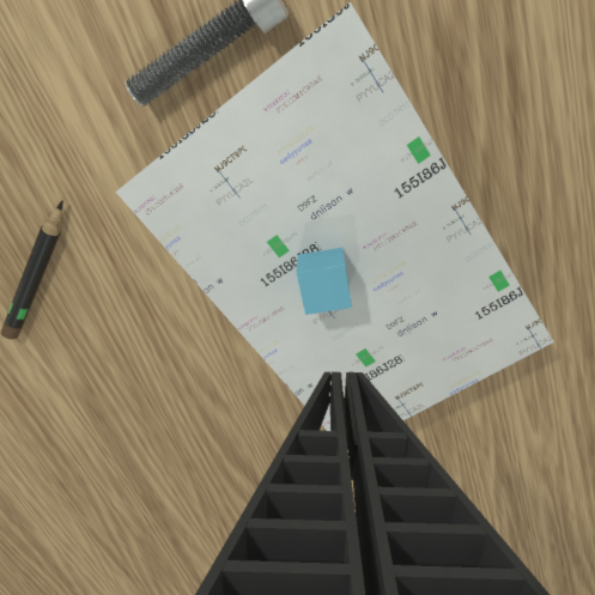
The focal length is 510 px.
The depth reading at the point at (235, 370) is 35.5 centimetres.
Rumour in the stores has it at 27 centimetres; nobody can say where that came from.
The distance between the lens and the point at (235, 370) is 35.5 centimetres.
